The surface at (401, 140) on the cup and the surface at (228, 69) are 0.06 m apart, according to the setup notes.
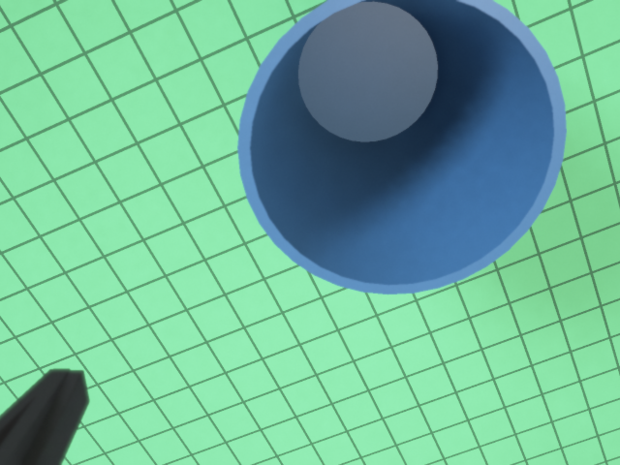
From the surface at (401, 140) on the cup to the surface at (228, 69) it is 0.06 m.
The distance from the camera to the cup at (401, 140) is 0.22 m.
